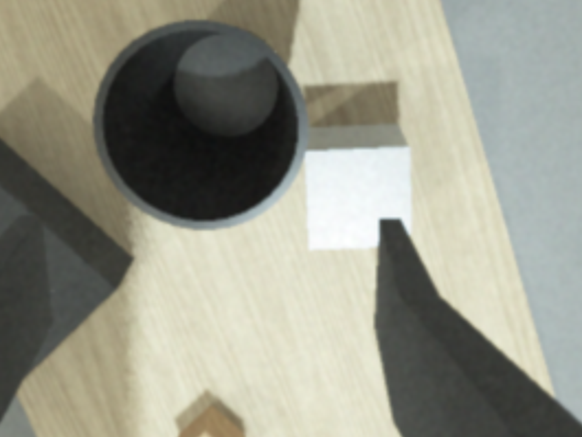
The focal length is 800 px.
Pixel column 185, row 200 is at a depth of 0.27 metres.
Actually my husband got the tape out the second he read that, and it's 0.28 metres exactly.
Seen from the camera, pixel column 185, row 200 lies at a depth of 0.28 metres.
